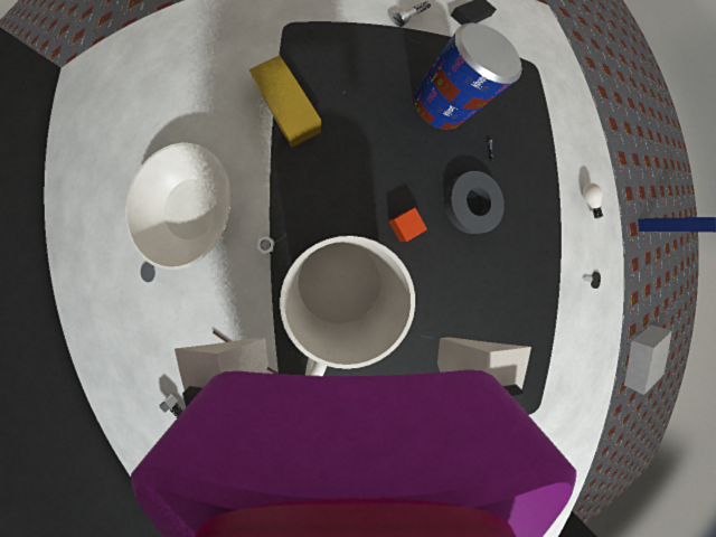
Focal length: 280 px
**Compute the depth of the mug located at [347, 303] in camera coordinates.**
It's 28.9 cm away.

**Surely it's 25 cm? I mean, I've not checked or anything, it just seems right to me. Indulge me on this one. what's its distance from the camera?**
The mug located at [347, 303] sits about 28.9 cm away.

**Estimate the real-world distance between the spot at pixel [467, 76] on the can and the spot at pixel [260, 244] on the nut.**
Around 24.3 cm.

